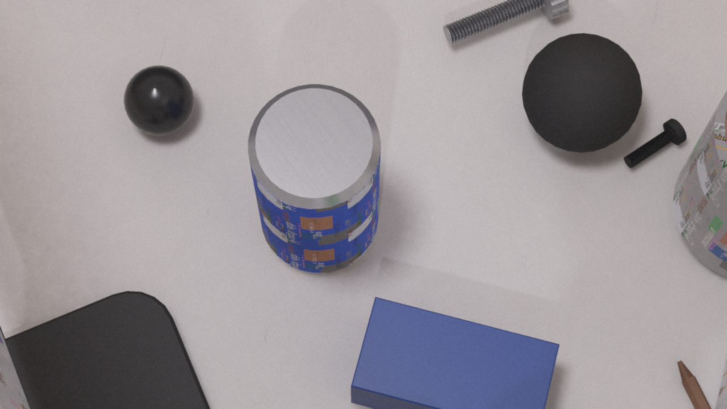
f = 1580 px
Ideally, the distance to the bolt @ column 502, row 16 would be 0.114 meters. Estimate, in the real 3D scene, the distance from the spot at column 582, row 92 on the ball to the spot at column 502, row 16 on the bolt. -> roughly 0.09 meters
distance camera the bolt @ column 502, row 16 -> Looks like 0.918 meters.
